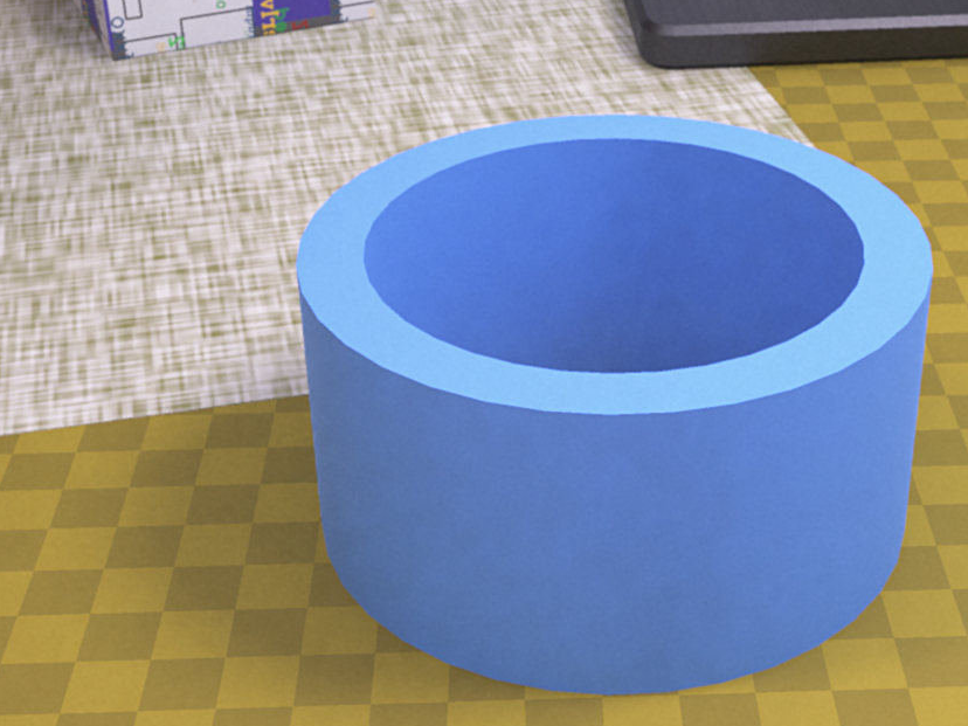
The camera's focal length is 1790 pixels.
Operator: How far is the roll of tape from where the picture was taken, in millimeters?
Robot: approximately 237 mm
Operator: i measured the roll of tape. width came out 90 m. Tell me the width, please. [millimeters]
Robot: That 90 m doesn't fit this picture. I'd estimate 90 mm.
